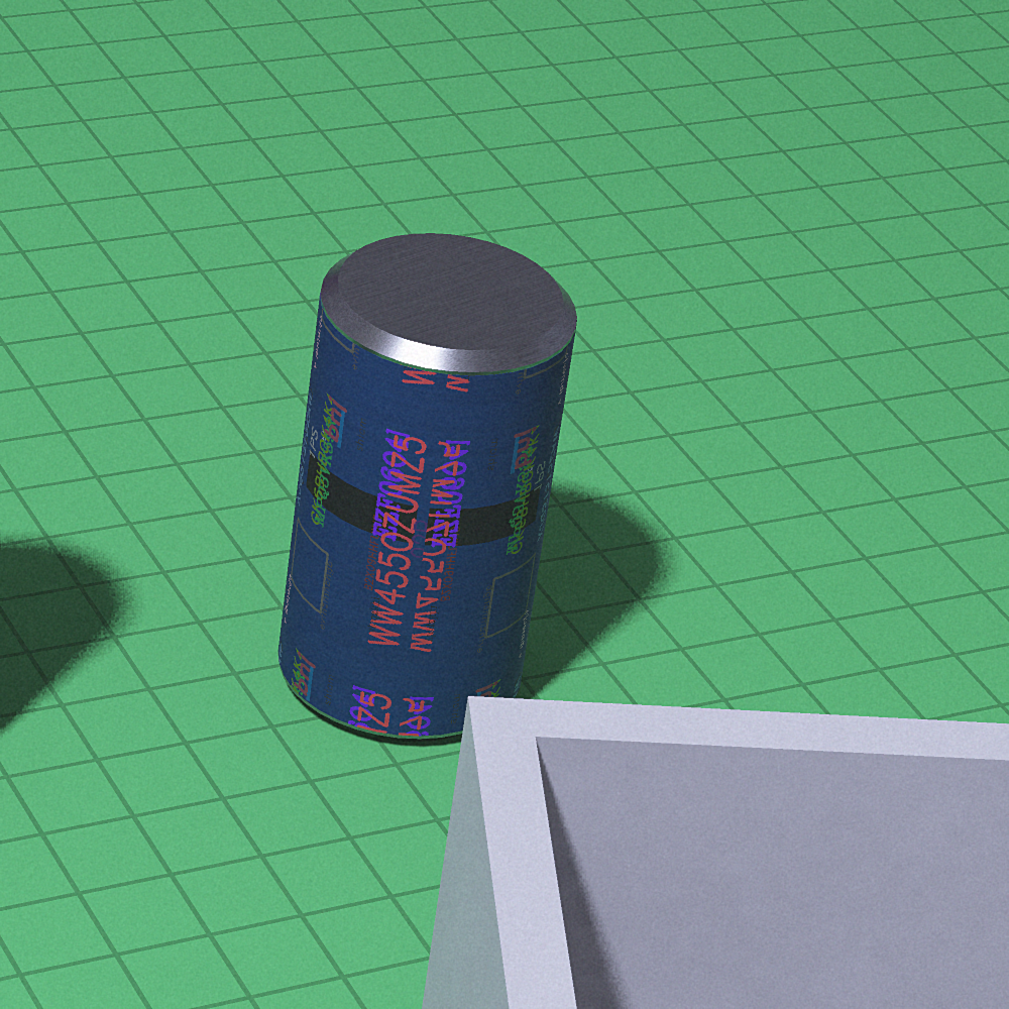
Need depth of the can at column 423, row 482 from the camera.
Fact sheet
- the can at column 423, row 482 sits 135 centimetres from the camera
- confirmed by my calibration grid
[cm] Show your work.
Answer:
Depth ≈ 135.0 cm (from the question)
There's nothing to calculate: the depth is 135.0 cm.
